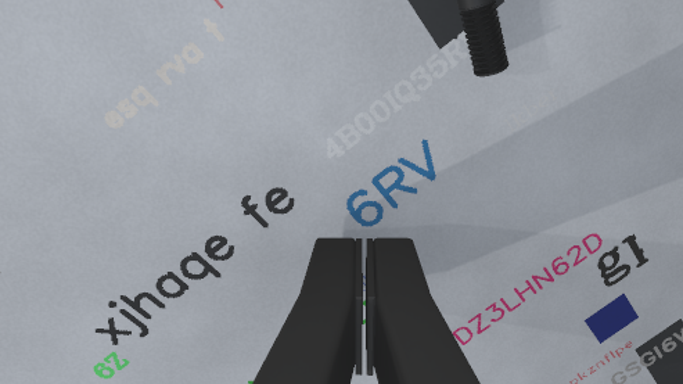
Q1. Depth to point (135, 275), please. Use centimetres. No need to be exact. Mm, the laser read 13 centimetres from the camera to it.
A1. 13

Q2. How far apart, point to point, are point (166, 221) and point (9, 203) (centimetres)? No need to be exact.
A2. 3

